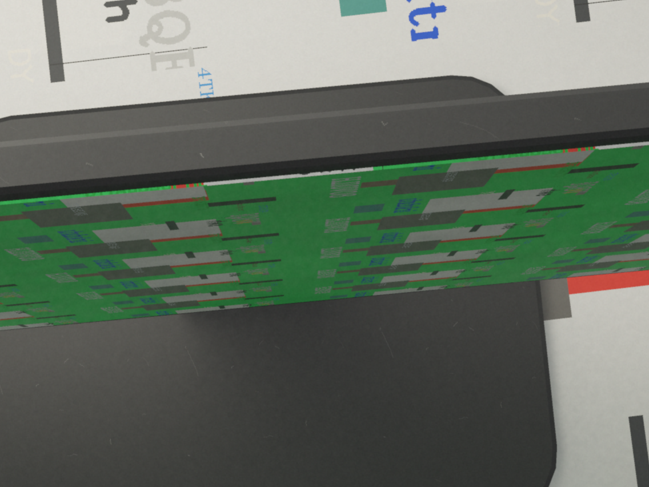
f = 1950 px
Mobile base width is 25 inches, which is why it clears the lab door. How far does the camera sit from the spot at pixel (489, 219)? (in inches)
15.7 inches
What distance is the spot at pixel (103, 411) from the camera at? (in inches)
28.8 inches
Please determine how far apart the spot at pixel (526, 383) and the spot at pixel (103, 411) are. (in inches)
6.3 inches
